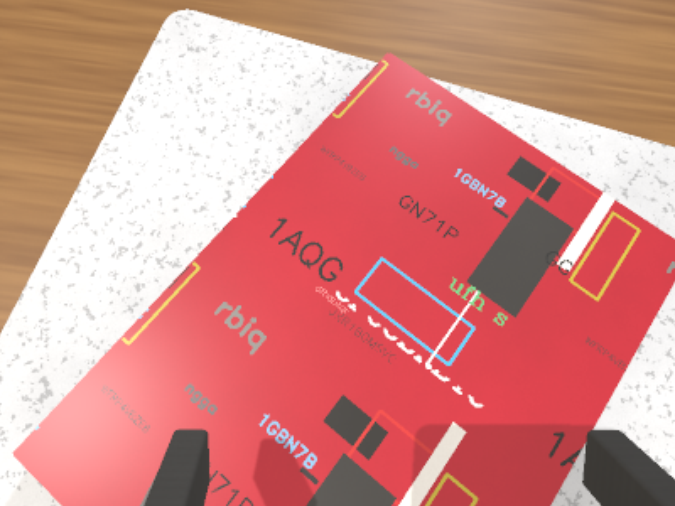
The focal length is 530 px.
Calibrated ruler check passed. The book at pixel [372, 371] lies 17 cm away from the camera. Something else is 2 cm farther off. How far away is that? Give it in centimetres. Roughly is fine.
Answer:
That comes to 19 cm.
